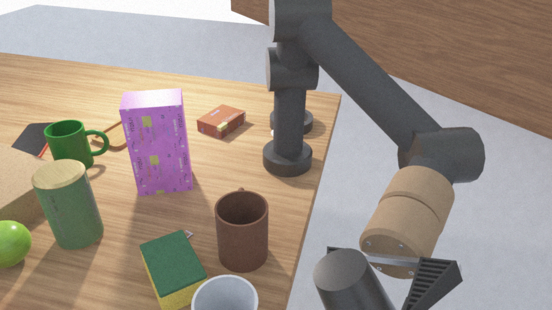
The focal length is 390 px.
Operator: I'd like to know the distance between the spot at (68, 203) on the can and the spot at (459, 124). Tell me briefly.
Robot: About 282.9 centimeters, straight-line.
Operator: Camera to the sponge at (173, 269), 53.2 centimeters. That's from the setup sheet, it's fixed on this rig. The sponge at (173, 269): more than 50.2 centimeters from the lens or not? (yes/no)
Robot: yes
